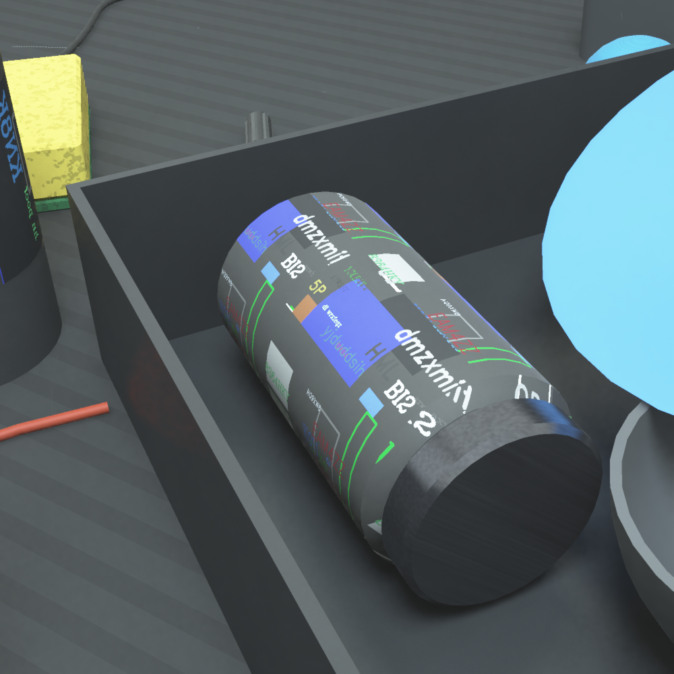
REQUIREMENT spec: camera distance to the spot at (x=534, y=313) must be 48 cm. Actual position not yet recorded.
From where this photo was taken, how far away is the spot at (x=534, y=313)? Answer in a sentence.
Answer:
The spot at (x=534, y=313) is at a depth of 42.4 cm.
